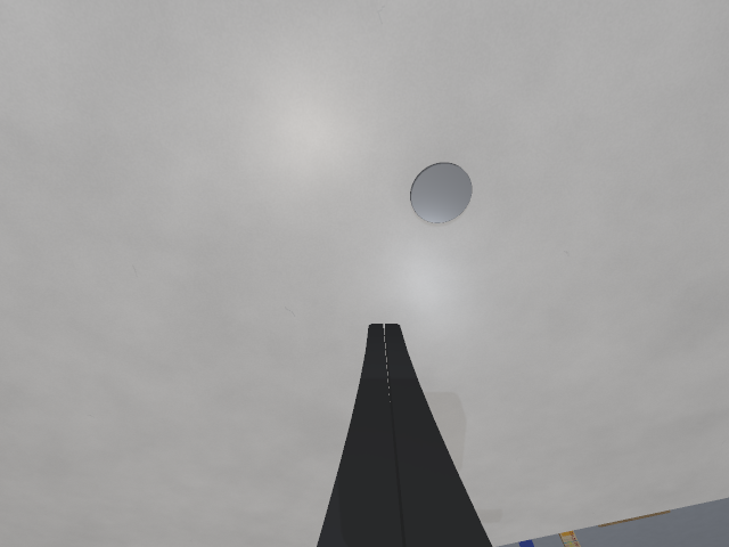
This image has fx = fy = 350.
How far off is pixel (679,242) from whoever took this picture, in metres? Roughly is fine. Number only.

0.15

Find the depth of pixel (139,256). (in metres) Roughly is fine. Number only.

0.14

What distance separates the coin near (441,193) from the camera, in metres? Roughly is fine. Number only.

0.13

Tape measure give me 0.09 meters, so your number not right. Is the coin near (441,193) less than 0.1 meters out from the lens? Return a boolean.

true

